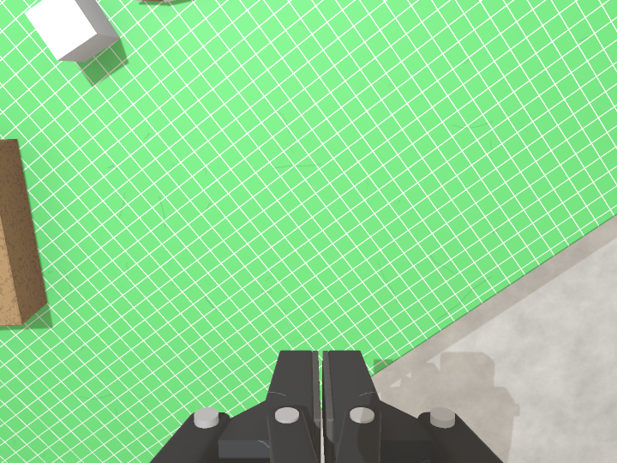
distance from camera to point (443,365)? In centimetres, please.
103.1 cm
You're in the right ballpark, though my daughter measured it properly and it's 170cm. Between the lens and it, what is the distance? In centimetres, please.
170 cm
